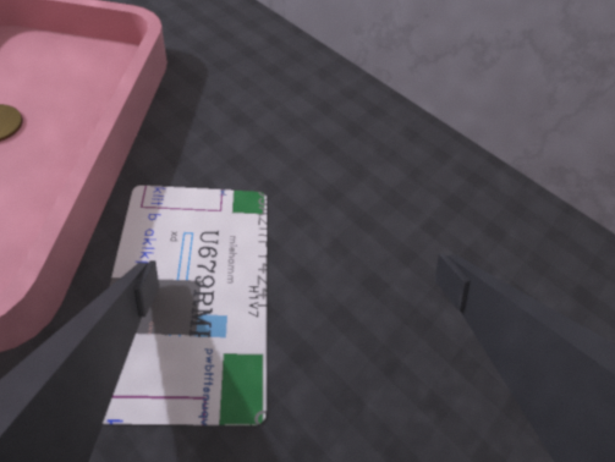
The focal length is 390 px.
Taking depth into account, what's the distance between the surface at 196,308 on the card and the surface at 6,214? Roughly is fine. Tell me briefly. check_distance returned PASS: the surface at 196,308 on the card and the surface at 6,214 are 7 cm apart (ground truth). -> I get 7 cm.
